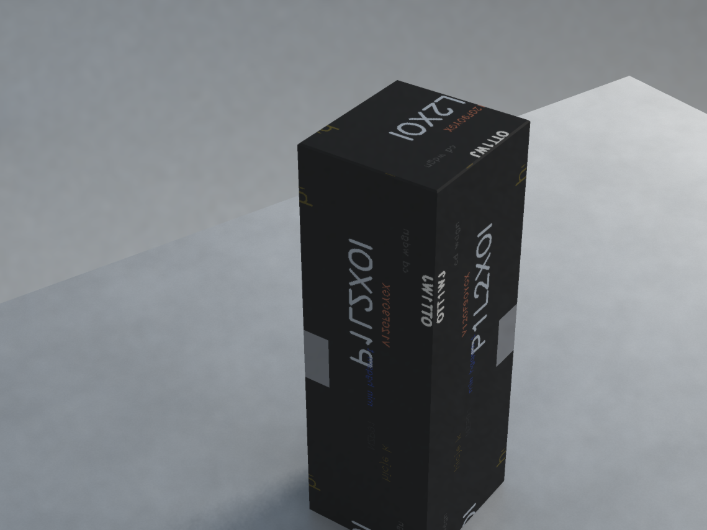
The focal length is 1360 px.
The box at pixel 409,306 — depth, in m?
About 0.568 m.
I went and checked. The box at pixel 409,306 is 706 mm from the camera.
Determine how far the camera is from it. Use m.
0.706 m.
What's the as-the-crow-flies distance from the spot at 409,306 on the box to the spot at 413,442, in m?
About 0.091 m.
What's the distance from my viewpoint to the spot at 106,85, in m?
About 3.308 m.
